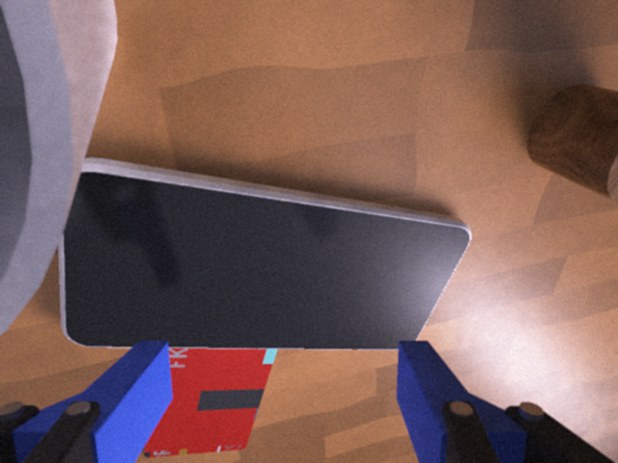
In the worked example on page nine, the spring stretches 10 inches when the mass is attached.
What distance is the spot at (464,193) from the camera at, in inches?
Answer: The depth of the spot at (464,193) is 6.2 inches.
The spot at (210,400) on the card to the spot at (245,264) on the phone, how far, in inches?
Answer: The vector from the spot at (210,400) on the card to the spot at (245,264) on the phone has a length of 3.5 inches.
